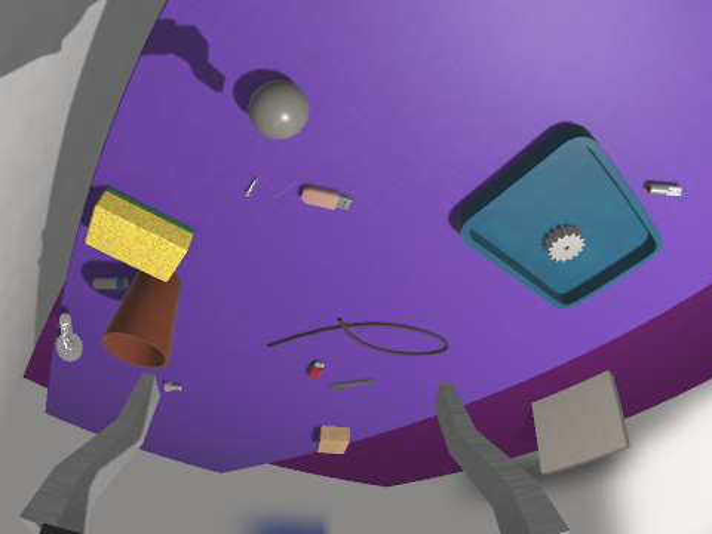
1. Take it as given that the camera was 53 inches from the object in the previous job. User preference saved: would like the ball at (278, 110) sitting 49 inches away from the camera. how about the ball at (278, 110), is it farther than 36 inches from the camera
nope
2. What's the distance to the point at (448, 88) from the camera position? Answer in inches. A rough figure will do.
11 inches
